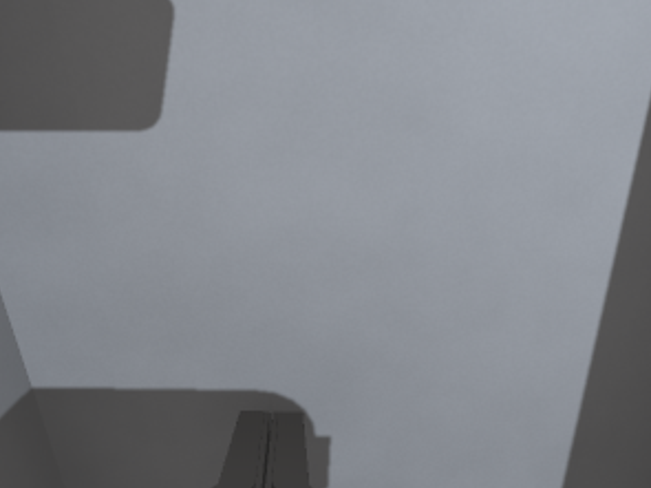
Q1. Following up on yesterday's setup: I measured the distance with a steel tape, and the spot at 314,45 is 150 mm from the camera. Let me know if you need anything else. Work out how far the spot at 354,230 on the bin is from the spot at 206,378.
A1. Straight line: 64 mm.

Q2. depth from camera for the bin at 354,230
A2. The camera is 170 mm from the bin at 354,230.

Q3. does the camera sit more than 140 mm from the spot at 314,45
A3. Yep

